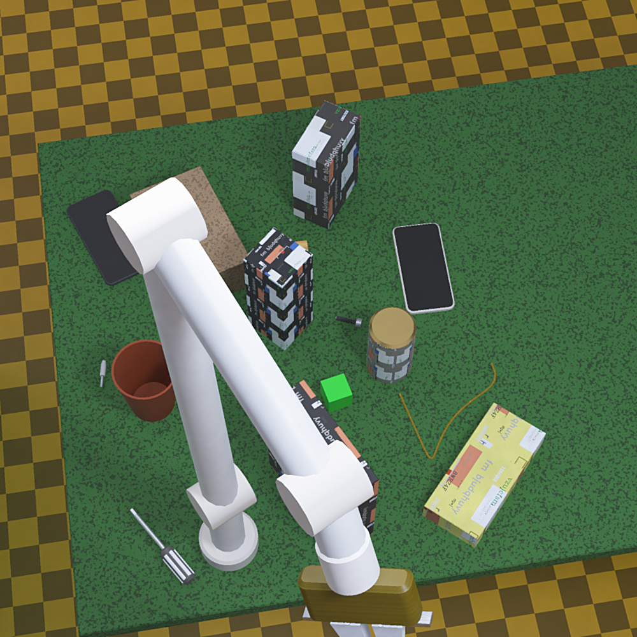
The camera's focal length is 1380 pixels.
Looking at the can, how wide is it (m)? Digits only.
0.06
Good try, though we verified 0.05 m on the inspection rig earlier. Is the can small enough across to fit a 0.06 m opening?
yes
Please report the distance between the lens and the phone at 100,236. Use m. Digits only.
1.65
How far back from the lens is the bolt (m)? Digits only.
1.6
